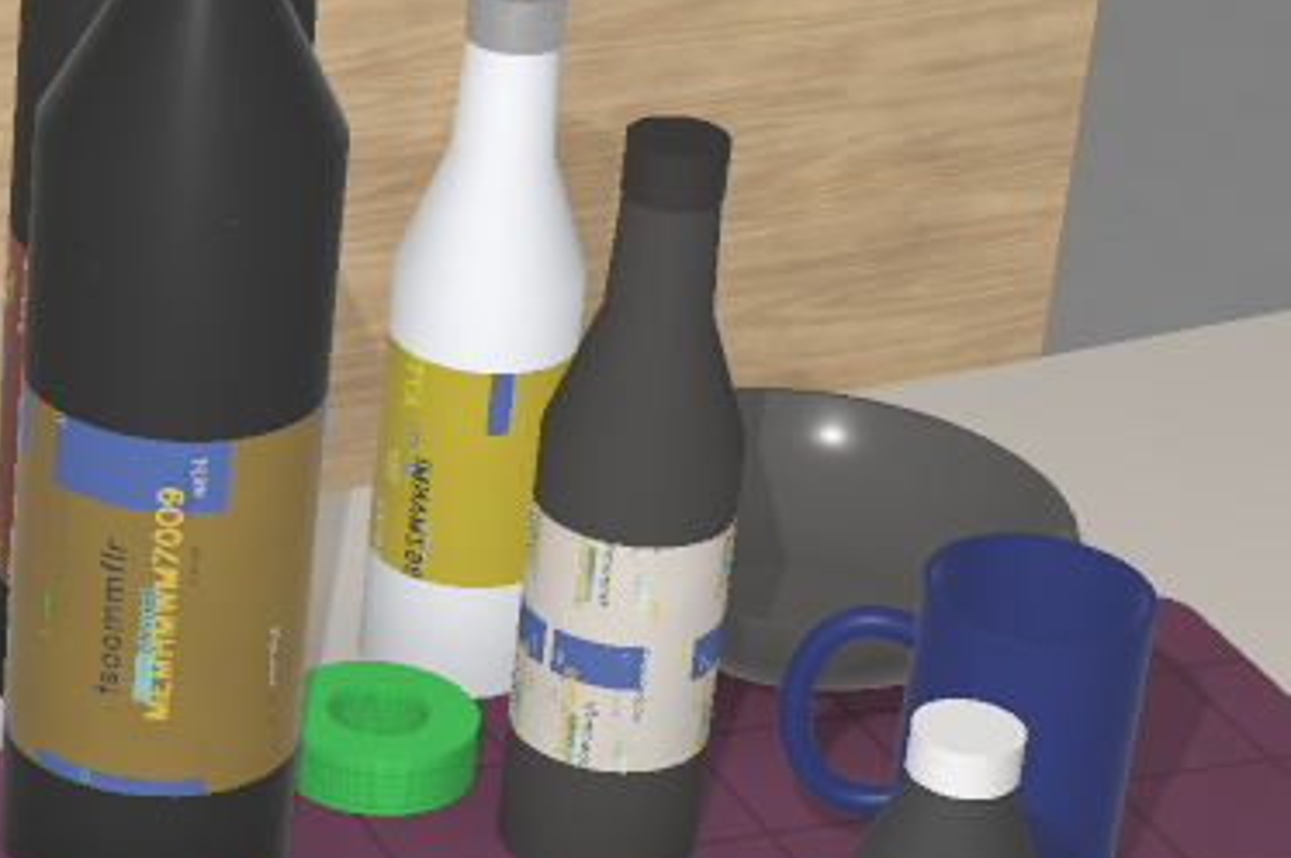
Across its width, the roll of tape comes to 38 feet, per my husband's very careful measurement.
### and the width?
It looks closer to 0.2 feet, so I'd double-check that 38 feet.

